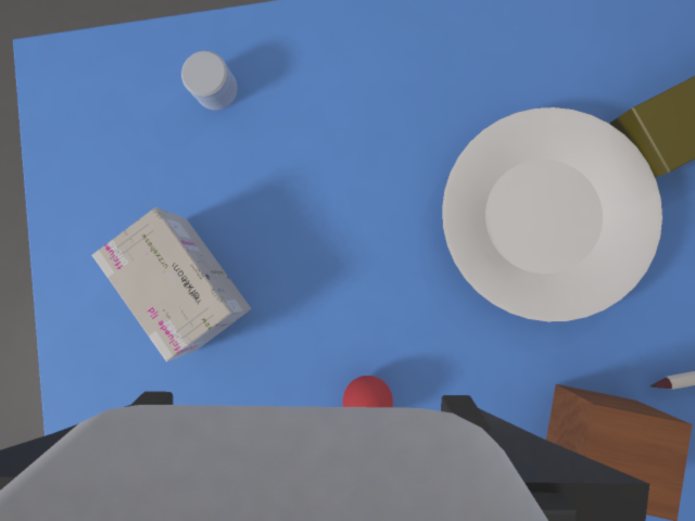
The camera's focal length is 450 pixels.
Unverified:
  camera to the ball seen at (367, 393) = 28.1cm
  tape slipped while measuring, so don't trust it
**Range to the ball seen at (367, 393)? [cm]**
28.4cm

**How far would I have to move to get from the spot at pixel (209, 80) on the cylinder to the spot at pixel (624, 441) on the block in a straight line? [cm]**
33.6cm

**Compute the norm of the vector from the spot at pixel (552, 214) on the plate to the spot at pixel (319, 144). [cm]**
16.9cm

